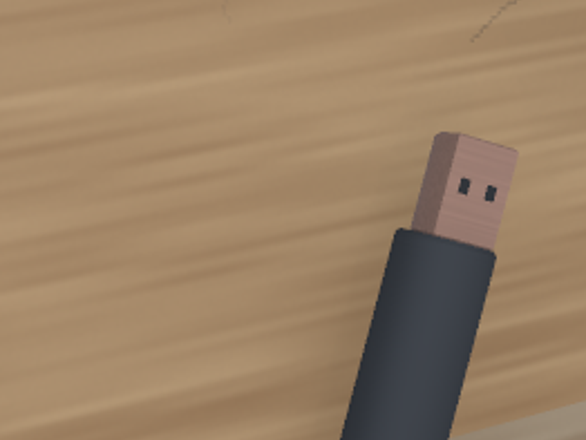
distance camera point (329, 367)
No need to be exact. 14 centimetres
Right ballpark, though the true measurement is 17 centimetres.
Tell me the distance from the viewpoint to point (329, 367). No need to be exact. 17 centimetres
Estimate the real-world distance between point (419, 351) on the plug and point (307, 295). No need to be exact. 2 centimetres
